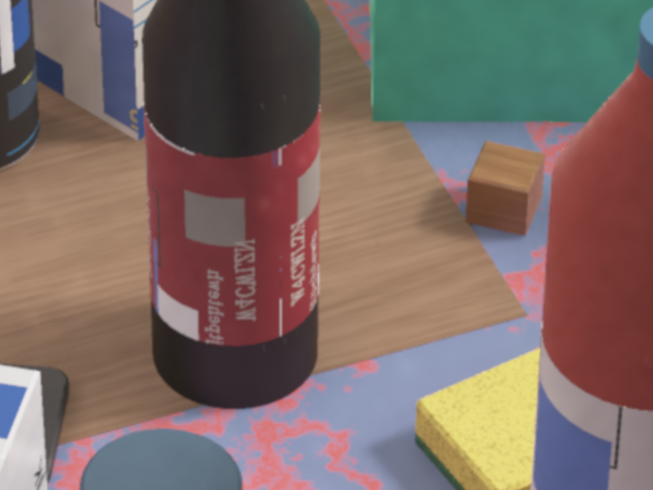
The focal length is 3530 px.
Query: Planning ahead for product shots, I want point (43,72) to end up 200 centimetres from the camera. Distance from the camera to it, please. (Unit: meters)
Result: 1.75 meters
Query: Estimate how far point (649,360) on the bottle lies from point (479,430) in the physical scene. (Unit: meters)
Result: 0.2 meters
